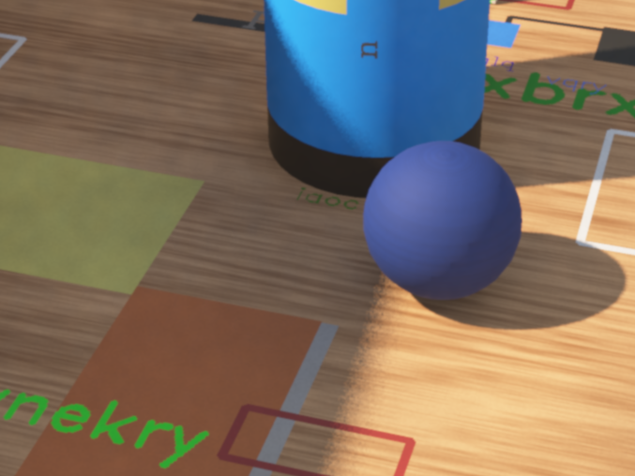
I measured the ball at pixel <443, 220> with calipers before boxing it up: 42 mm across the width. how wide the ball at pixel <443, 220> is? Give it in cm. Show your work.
True size = 4.2 cm (as stated)
So the width is 4.2 cm.
